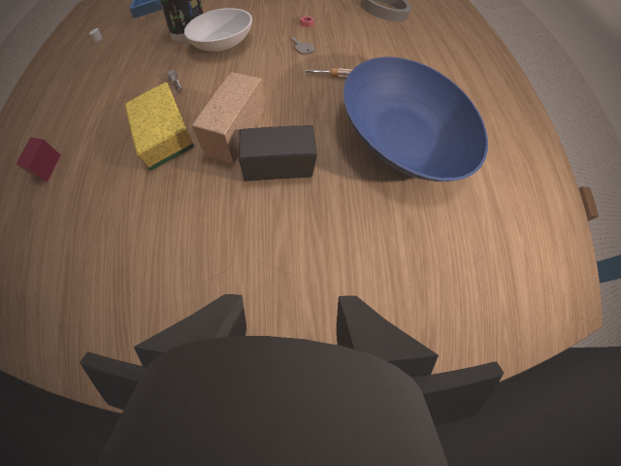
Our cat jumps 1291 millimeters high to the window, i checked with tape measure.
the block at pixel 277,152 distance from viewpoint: 223 millimeters
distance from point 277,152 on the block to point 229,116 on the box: 56 millimeters
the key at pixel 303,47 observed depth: 321 millimeters
